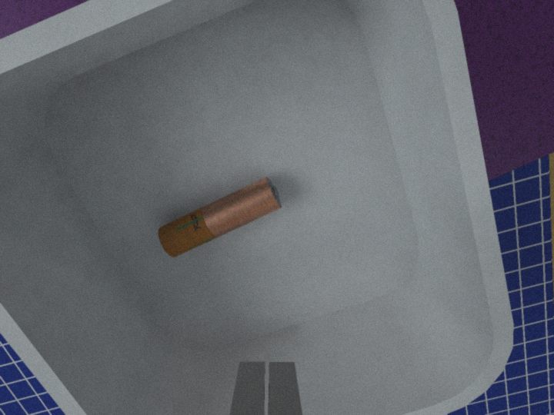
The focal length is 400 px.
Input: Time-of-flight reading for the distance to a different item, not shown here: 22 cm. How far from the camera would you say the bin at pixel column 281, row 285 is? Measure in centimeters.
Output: about 24 cm
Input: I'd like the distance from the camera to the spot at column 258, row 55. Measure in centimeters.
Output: about 19 cm
